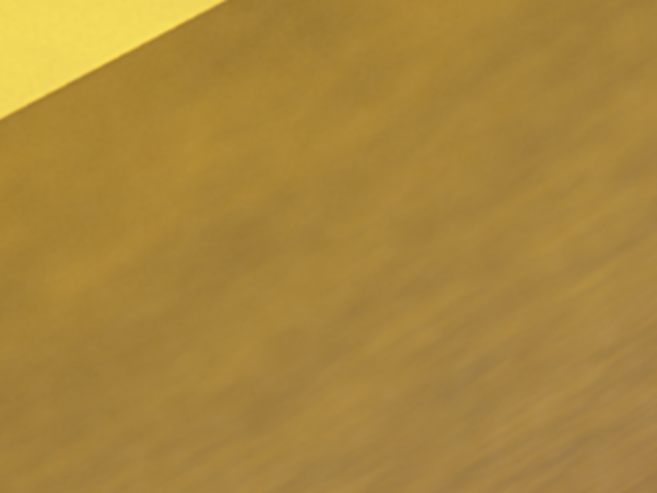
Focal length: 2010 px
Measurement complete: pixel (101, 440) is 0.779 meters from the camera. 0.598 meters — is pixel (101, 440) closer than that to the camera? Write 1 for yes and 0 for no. 0
